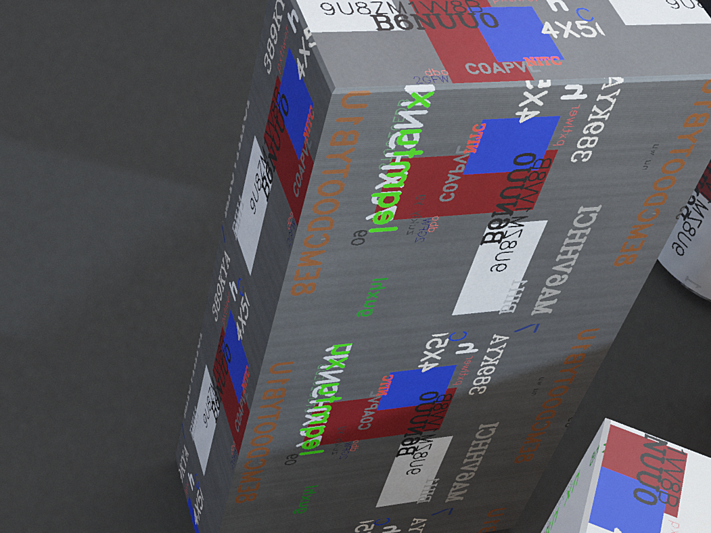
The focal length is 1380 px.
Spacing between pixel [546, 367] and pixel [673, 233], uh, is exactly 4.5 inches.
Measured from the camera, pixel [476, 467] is 10.7 inches away.
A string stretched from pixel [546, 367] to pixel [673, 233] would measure 4.5 inches.
